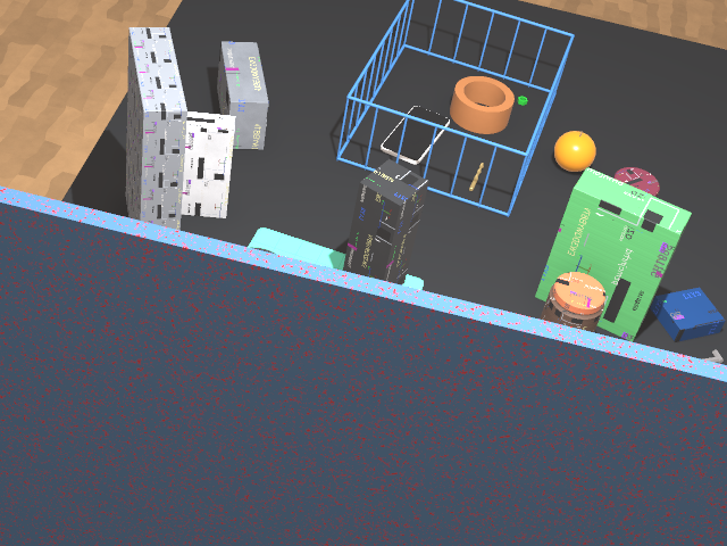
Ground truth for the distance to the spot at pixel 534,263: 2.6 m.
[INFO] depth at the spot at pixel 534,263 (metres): 2.6
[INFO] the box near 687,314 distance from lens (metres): 2.5
